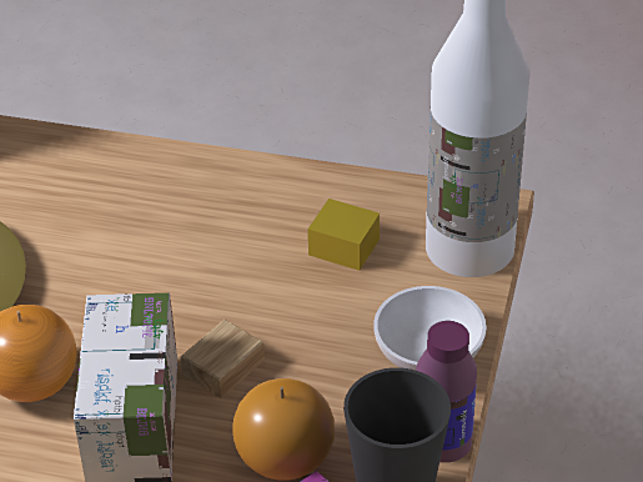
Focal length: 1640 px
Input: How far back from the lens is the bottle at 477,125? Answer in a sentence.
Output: The bottle at 477,125 has a depth from the camera of 1265 millimeters.
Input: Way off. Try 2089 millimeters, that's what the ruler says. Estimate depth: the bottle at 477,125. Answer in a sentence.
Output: Along the camera's viewing axis, the bottle at 477,125 is 2089 millimeters out.
